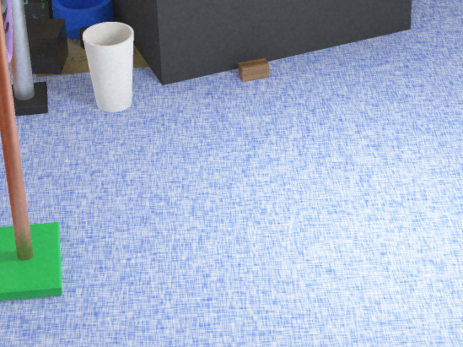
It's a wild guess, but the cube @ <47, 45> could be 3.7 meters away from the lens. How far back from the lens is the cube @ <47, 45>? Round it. 2 meters
